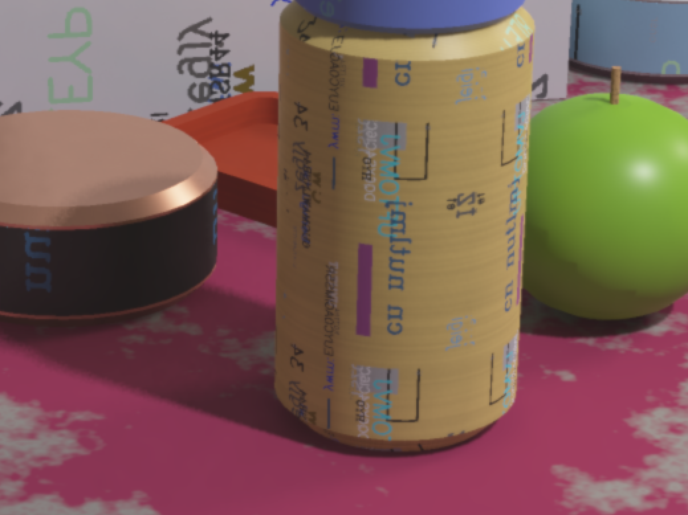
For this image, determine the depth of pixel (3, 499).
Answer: 63.9 cm
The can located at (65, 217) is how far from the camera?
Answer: 71.8 cm
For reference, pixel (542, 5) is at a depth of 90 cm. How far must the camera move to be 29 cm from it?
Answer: 61 cm
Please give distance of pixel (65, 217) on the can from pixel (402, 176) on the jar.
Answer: 12.2 cm
